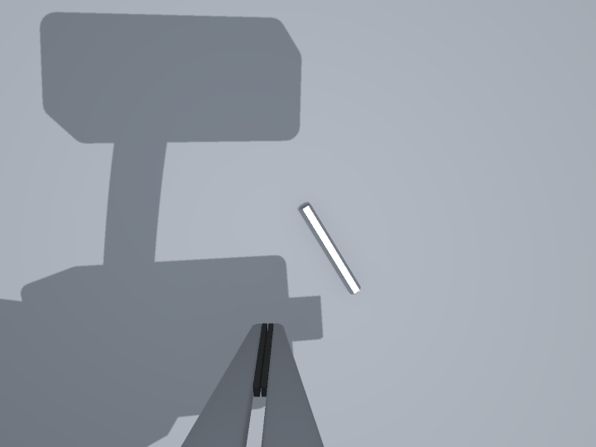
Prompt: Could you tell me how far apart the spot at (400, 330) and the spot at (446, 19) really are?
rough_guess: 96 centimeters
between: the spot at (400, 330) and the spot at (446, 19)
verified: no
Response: 12.4 centimeters

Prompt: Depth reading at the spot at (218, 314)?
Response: 13.3 centimeters

